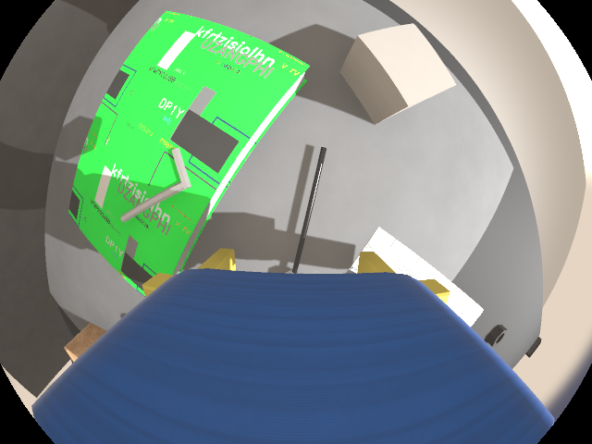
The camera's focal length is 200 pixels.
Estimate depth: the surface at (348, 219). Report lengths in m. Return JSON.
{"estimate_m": 0.132}
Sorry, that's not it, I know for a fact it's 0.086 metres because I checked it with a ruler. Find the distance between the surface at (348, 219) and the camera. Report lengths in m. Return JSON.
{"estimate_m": 0.086}
